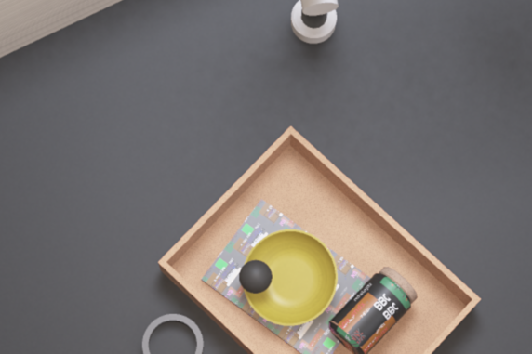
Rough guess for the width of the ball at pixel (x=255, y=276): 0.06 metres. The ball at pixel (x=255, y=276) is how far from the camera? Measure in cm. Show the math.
Real size ≈ 5.0 cm
Opposite edges: (239, 276), (272, 276)
Apparent size = 272 - 239 = 33 px
Focal length ≈ 1610 px
Distance = focal length * real size / apparent size = 1610 * 5.0 / 33 = 243.9 cm
